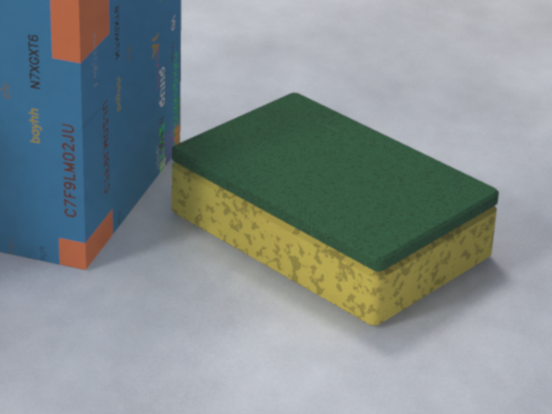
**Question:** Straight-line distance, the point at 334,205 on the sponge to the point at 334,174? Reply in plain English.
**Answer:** Somewhere around 21 millimetres.

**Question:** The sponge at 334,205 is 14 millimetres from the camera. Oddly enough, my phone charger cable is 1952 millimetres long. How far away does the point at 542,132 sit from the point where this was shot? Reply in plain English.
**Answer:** About 677 millimetres.

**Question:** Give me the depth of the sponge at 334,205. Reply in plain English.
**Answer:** I think there's been a mix-up: it looks like 567 millimetres, not 14 millimetres.

